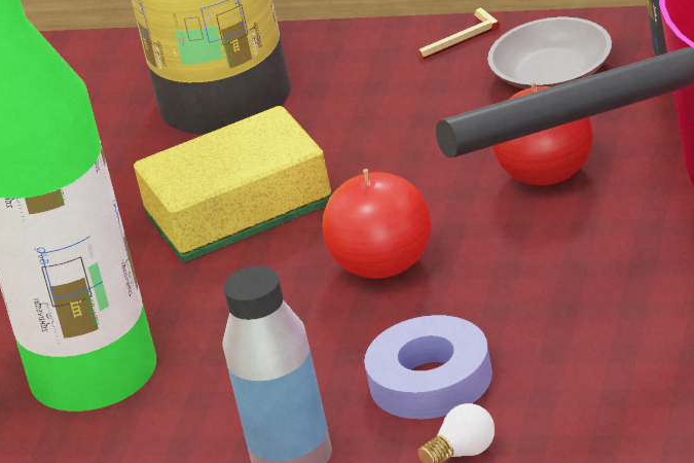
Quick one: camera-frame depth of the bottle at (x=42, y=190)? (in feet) 6 ft.
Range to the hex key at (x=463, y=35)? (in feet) 7 ft.
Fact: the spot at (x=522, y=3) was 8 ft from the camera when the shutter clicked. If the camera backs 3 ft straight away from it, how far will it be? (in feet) 11 ft.
